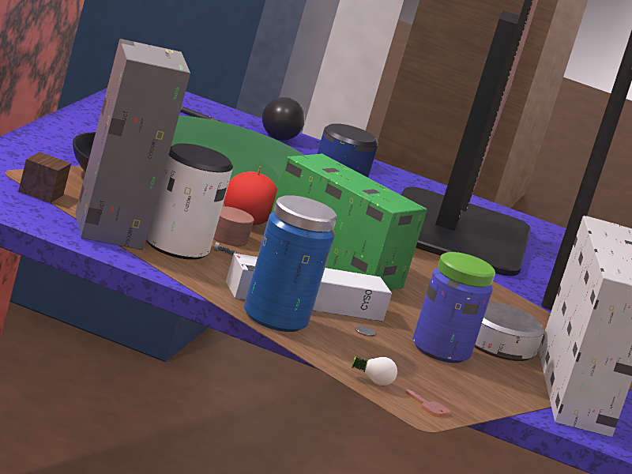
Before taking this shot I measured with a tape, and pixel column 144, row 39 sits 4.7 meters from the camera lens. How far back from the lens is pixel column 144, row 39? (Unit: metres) 4.7 meters
